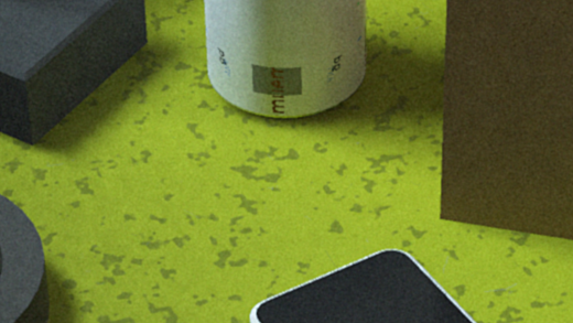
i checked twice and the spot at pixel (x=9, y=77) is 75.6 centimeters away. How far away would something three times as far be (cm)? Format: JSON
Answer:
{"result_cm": 226.8}
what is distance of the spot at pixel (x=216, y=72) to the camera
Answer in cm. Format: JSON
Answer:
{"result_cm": 77.9}
